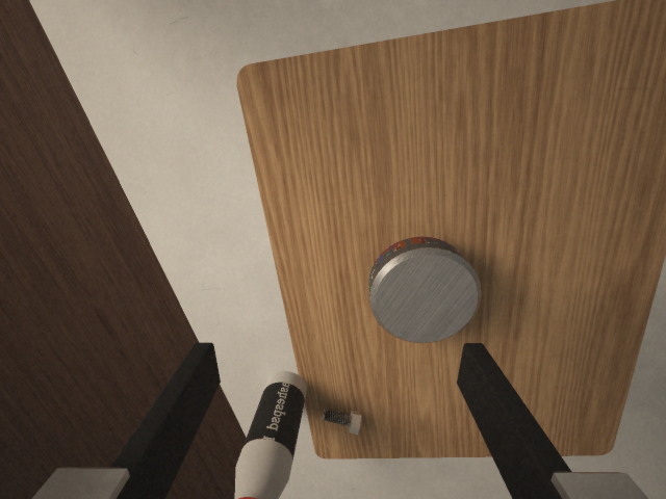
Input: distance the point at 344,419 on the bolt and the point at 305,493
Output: About 15.5 centimeters.
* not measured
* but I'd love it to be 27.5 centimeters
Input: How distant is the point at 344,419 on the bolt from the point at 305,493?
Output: ~15.5 centimeters
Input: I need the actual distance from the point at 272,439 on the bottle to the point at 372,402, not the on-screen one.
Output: Straight line: 11.8 centimeters.
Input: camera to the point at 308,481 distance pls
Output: Maybe 37.1 centimeters.
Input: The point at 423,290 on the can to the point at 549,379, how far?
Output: Looks like 18.1 centimeters.
